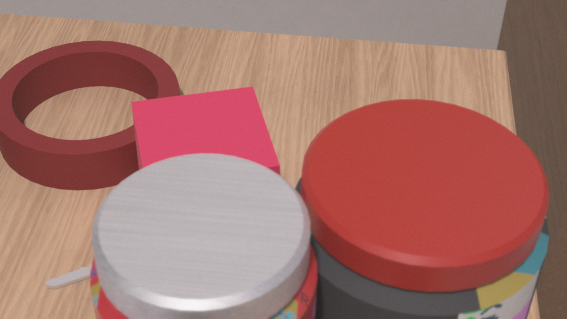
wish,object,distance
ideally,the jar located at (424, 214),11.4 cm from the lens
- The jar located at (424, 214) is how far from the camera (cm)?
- 28.4 cm
